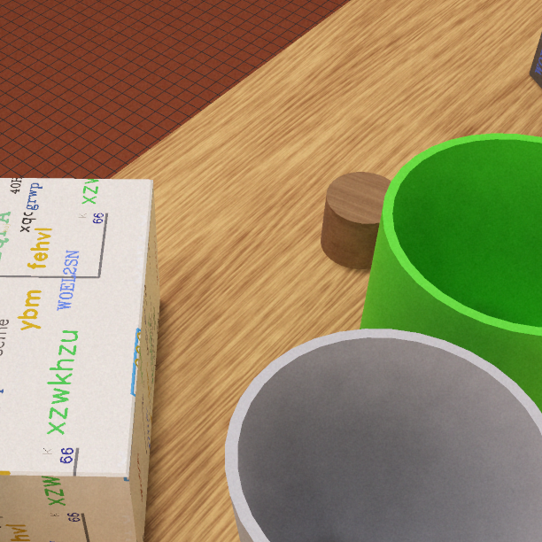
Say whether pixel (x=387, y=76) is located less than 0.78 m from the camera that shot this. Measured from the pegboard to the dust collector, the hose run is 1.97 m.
Yes.
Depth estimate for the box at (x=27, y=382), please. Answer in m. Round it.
Approx. 0.27 m.
